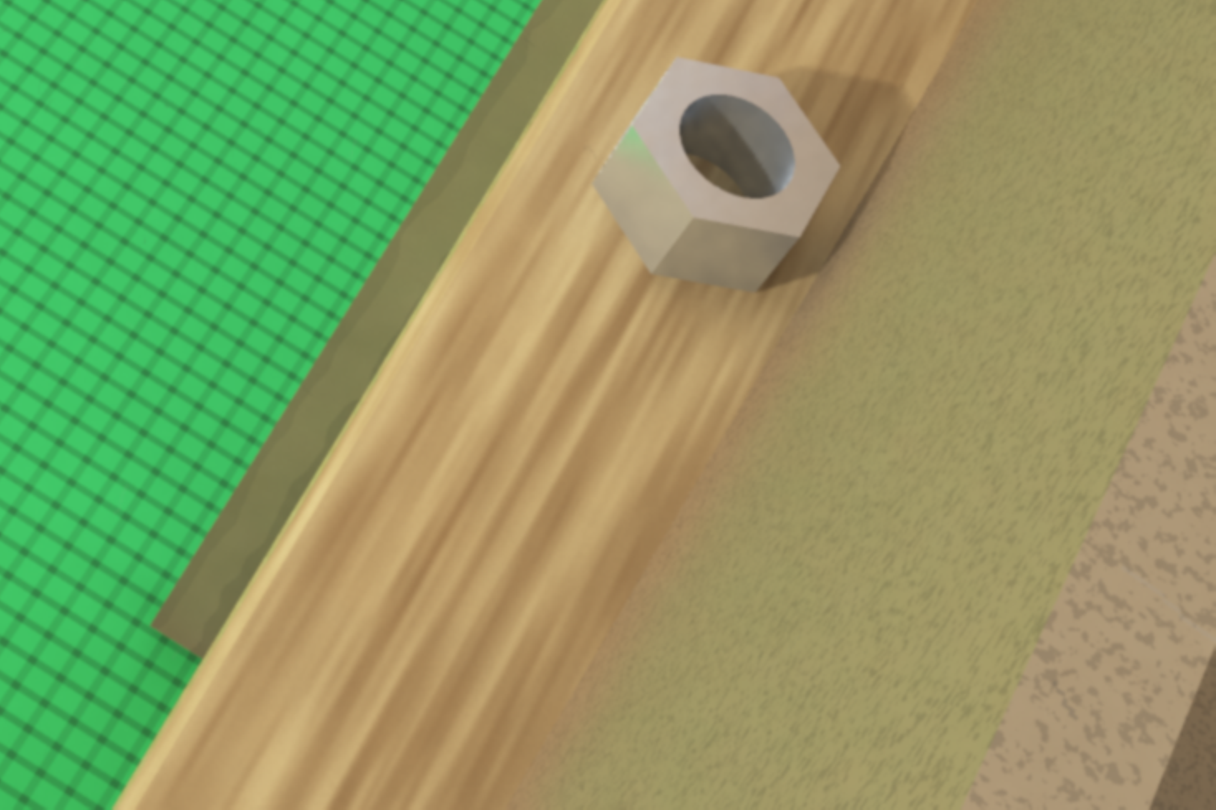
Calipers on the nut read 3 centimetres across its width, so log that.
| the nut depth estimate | 49 centimetres |
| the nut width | 3 centimetres |
